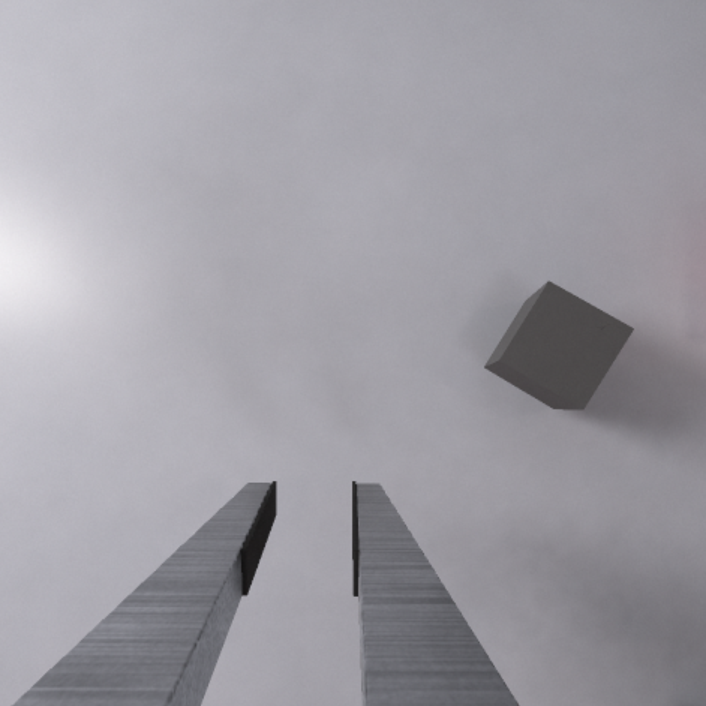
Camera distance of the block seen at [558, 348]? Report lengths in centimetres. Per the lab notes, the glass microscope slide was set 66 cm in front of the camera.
About 14.7 centimetres from the camera.
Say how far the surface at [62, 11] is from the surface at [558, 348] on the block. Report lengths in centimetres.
Approximately 24.7 centimetres.
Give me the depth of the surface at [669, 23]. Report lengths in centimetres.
About 18.4 centimetres.
